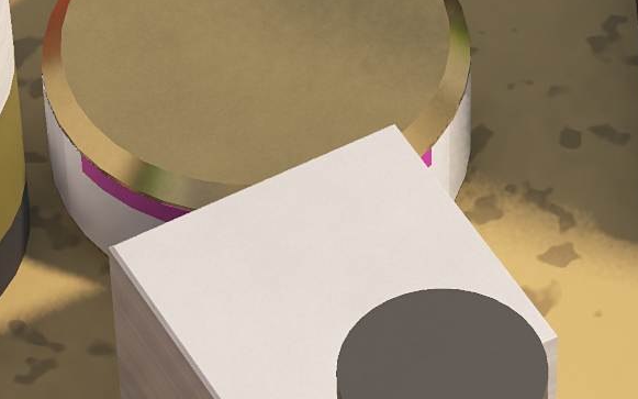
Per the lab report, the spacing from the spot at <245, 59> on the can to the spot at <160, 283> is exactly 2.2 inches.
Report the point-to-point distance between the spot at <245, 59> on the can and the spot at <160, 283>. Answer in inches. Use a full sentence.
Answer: The segment joining the spot at <245, 59> on the can and the spot at <160, 283> has a length of 2.2 inches.
